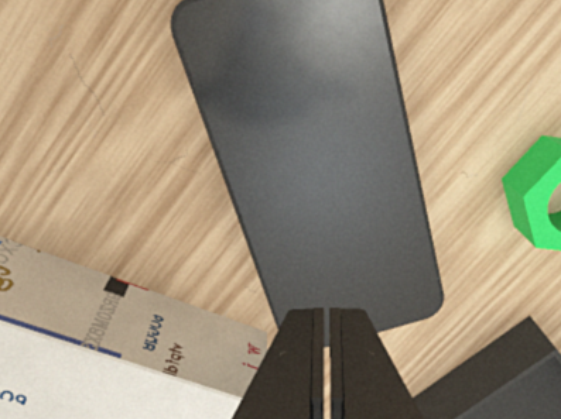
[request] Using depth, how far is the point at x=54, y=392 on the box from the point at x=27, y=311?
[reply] 0.028 m
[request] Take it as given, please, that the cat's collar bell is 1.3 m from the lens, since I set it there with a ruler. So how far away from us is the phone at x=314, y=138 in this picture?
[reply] 0.194 m
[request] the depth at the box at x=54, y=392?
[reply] 0.185 m
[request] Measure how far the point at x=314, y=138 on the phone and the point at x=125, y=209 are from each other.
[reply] 0.076 m
